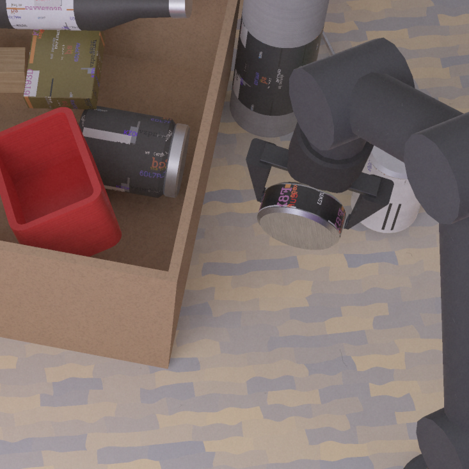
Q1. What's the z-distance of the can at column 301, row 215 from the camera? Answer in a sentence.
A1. Relative to the camera, the can at column 301, row 215 sits at a depth of 1.4 m.

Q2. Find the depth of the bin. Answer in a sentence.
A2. The z-distance from the camera to the bin is 1.49 m.

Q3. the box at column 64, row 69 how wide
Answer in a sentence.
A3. The physical width of the box at column 64, row 69 comes out to 0.08 m.

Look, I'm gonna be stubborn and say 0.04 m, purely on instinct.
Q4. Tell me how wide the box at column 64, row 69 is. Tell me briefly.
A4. The box at column 64, row 69 measures 0.08 m across.

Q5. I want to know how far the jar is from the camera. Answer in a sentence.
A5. The z-distance from the camera to the jar is 1.51 m.

